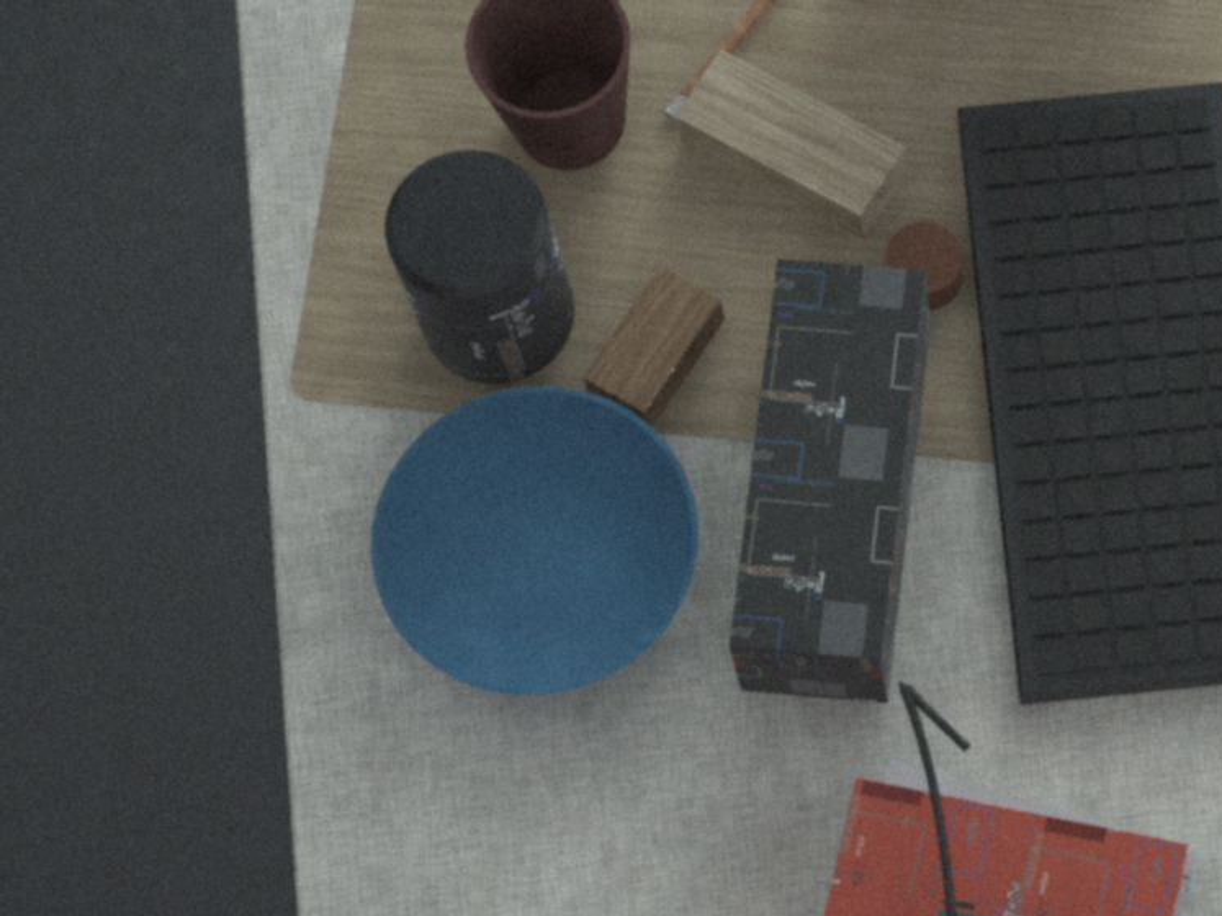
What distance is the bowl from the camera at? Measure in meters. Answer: ~1.87 m.
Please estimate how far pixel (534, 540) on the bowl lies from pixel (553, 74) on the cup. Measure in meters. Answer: ~0.24 m.
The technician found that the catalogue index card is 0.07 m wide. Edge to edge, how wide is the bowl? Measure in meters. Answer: ~0.15 m.
